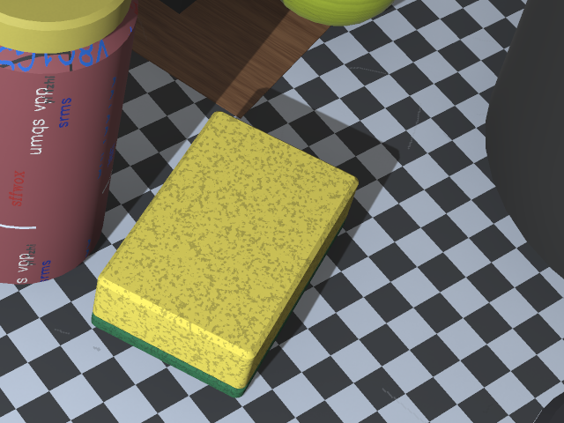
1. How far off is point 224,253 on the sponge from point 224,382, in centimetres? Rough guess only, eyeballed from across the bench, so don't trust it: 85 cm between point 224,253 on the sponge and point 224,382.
5 cm
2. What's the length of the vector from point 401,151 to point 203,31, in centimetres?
10.6 cm
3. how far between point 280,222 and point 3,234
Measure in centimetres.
11 cm
